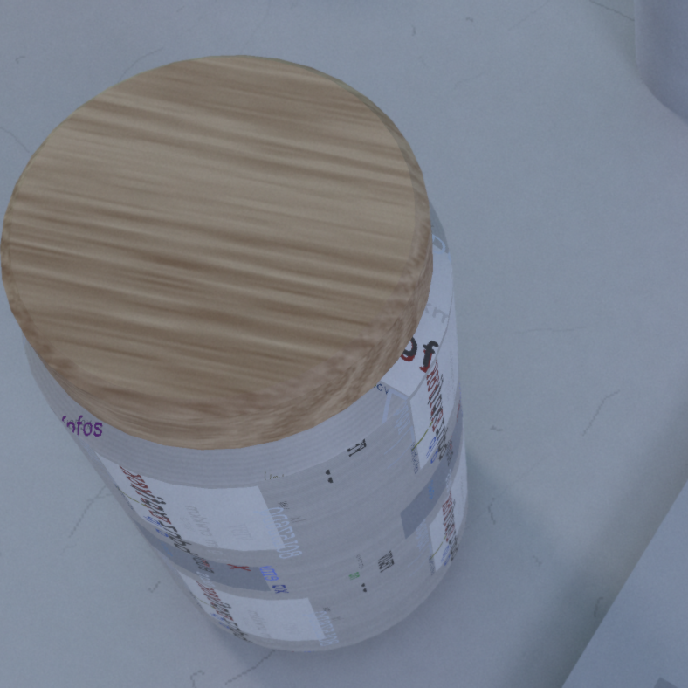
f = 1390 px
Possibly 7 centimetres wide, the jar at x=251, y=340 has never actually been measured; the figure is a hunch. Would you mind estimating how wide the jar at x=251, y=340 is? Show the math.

Distance ≈ 21.2 cm
Endpoints: (59, 419), (453, 290)
Apparent size = √((453 − 59)² + (419 − 290)²) = 415 px
Actual size = distance × apparent size / focal length = 21.2 × 415 / 1390 = 6.3 cm
